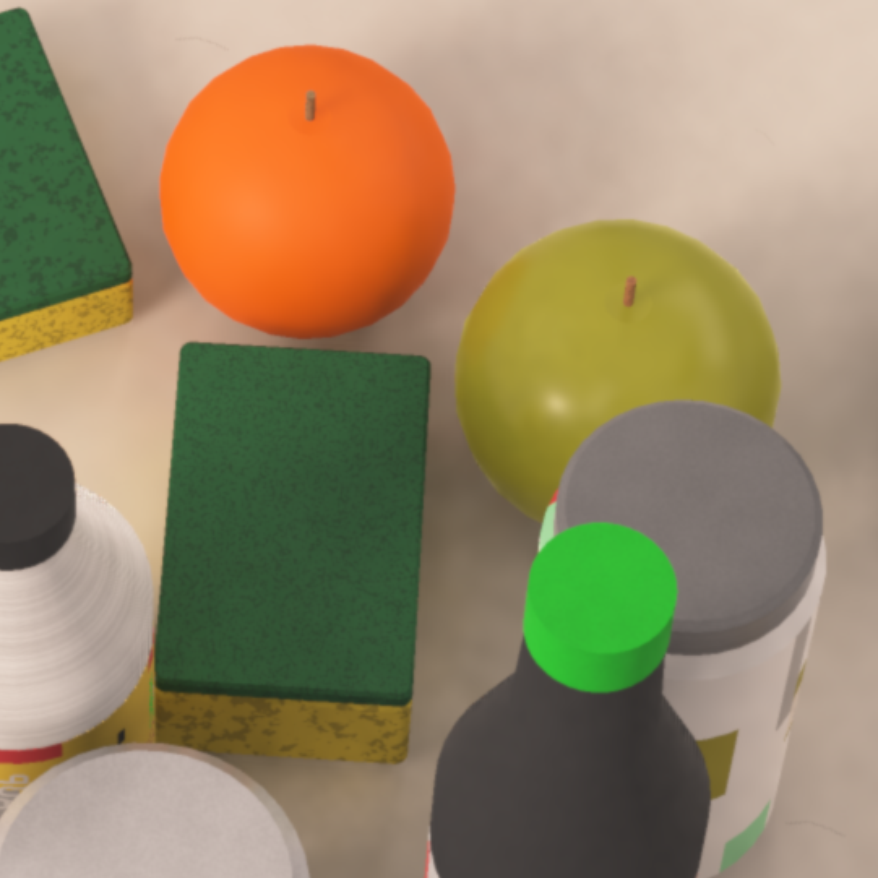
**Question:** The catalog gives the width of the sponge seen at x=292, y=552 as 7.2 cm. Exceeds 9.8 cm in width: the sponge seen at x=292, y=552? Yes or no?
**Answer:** No

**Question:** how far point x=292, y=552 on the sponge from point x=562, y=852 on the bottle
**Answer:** 21.8 cm

